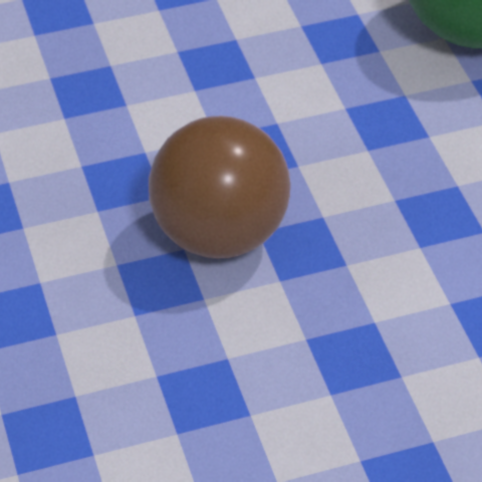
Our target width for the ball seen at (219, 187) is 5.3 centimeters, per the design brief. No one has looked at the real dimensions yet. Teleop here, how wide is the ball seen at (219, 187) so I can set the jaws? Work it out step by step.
Distance from the camera: about 44.7 cm
Edge pixels: (149, 186), (289, 186)
Size in the image = 289 - 149 = 140 px
Focal length: about 1630 px
True size = distance from the camera * size in the image / focal length = 44.7 * 140 / 1630 = 3.8 cm
